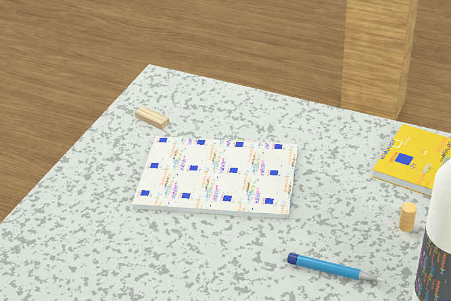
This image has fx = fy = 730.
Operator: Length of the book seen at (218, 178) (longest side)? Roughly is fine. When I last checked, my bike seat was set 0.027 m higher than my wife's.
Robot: 0.25 m
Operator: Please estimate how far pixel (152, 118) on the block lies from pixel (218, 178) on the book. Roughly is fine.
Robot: 0.2 m
